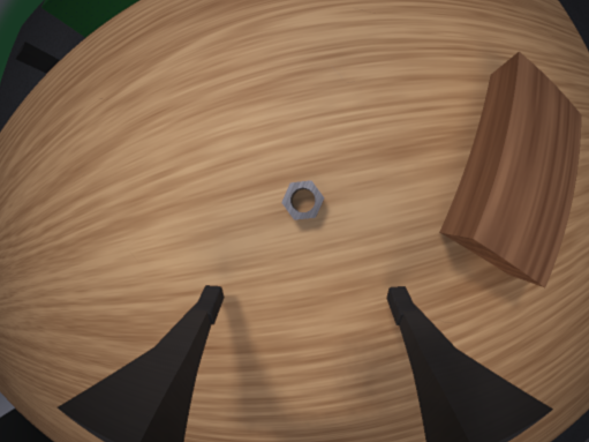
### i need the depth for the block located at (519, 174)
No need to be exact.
about 7 centimetres

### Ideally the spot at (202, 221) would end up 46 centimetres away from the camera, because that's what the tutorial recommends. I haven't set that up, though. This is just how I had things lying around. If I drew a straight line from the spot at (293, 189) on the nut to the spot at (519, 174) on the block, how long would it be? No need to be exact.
about 10 centimetres

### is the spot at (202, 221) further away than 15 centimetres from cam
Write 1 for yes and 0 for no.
0

